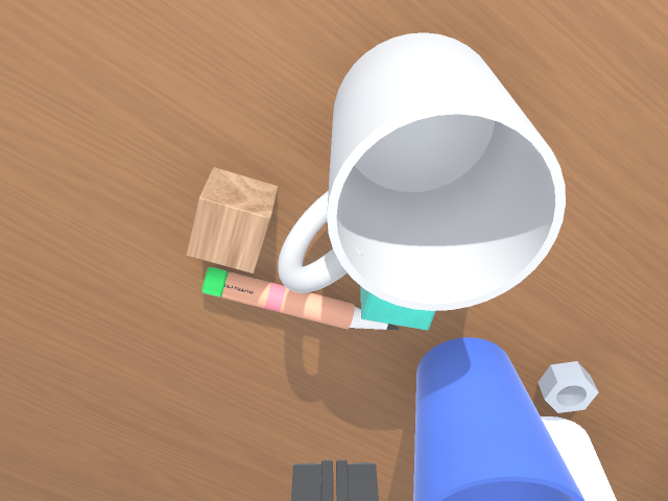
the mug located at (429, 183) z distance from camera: 26 cm
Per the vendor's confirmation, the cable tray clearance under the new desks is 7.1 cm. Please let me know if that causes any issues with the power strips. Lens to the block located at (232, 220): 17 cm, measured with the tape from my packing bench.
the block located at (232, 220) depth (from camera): 17 cm
